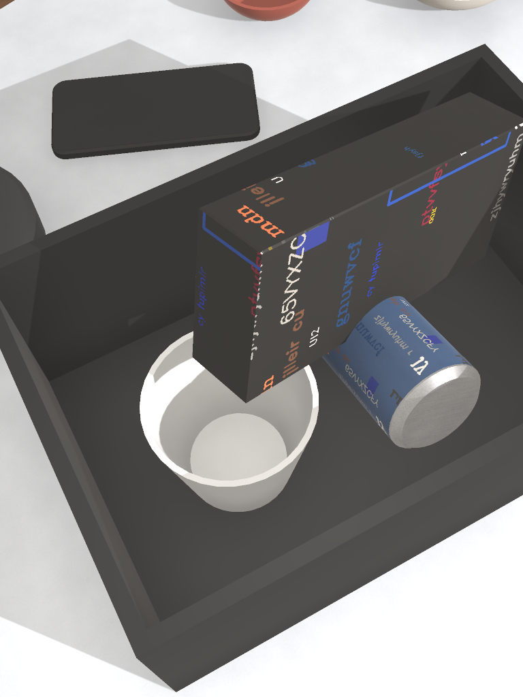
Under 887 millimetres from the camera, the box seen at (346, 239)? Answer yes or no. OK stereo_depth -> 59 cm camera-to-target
yes
